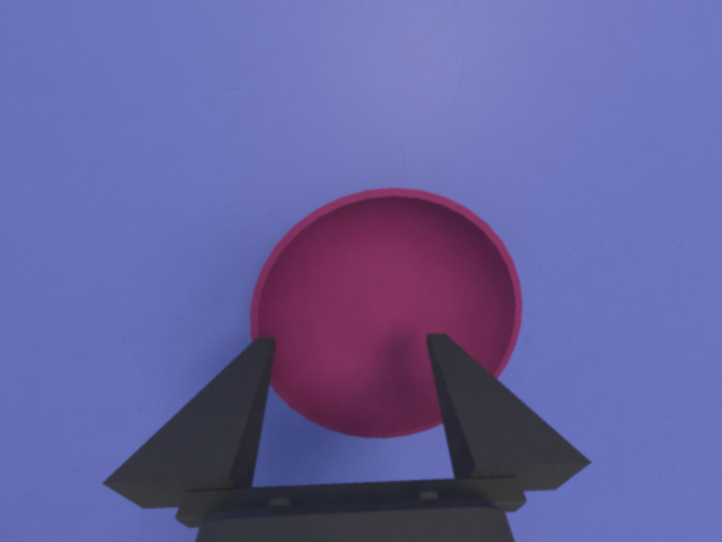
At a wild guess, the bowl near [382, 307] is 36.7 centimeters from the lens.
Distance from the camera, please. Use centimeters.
14.4 centimeters
